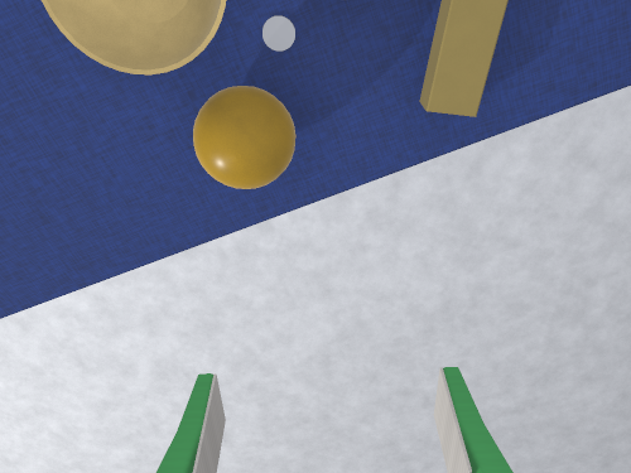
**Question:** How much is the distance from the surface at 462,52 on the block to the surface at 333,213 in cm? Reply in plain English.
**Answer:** The distance from the surface at 462,52 on the block to the surface at 333,213 is 95.3 cm.

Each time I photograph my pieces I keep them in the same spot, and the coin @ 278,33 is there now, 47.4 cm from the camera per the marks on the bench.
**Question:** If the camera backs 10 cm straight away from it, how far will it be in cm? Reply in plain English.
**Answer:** Going by the figure you gave, it's 57.4 cm.

